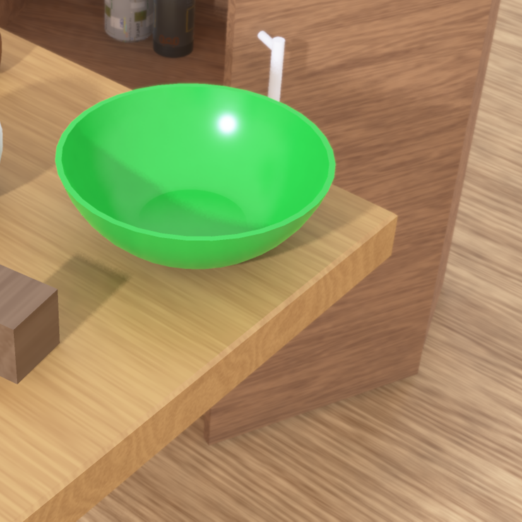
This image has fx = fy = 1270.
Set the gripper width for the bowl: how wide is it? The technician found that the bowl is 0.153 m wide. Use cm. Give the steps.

Actual size = 15.3 cm (from the question)
There's nothing to calculate: the width is 15.3 cm.
